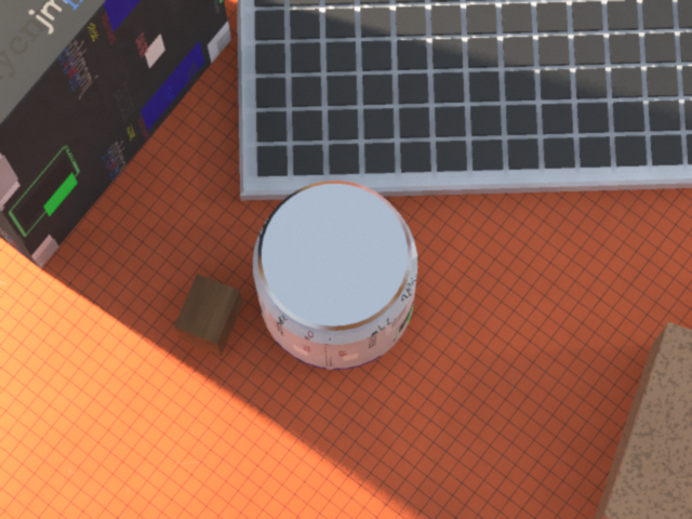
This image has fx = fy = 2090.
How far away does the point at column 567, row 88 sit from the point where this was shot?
Approx. 1.114 meters

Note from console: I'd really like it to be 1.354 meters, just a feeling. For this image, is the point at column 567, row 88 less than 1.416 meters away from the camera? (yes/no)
Yes

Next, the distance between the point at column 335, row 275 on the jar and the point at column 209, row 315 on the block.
Approx. 0.09 meters

